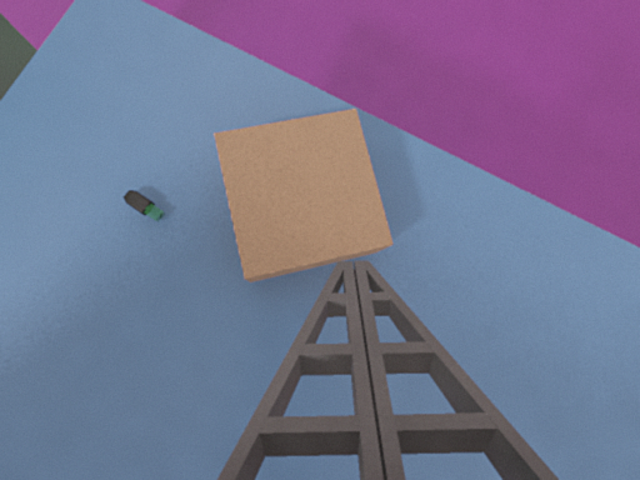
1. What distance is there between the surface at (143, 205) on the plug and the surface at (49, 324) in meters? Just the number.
0.139
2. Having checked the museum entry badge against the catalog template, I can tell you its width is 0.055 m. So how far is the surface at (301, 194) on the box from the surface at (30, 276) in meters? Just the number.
0.27
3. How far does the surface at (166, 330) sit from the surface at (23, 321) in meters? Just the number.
0.129
